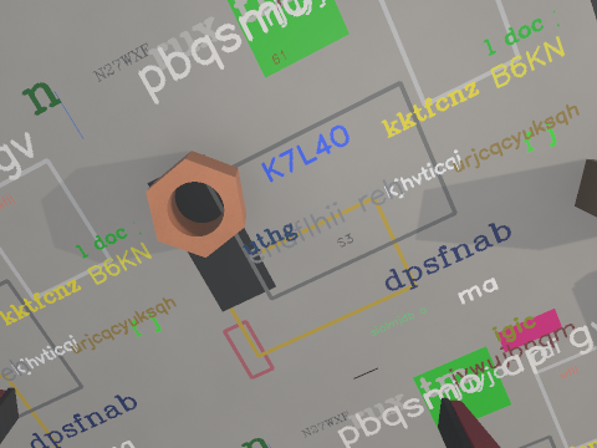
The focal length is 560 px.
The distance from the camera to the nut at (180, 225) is 24 centimetres.
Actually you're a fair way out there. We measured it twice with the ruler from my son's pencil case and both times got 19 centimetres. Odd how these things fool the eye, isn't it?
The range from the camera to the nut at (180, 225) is 19 centimetres.
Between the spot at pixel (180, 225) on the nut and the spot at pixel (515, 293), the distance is 13 centimetres.
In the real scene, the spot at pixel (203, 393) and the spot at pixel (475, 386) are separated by 11 centimetres, point to point.
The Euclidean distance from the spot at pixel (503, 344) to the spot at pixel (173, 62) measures 16 centimetres.
